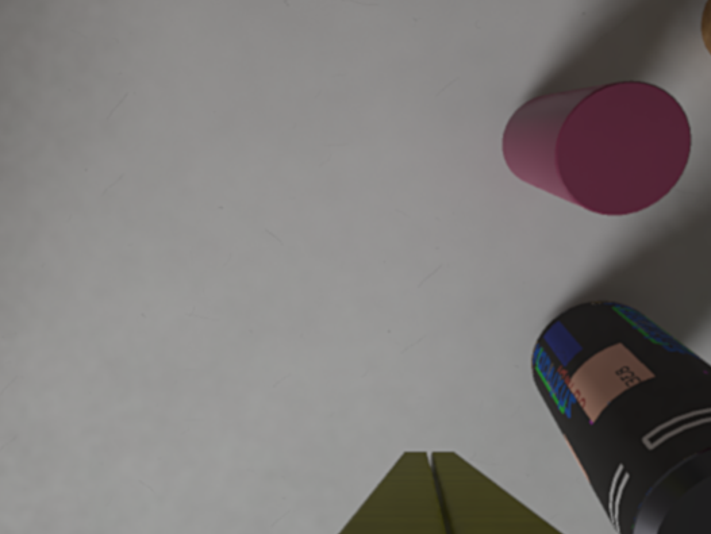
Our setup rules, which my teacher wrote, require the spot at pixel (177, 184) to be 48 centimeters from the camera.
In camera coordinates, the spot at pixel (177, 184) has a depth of 25 centimeters.
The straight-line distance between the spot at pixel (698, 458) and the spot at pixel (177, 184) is 24 centimeters.
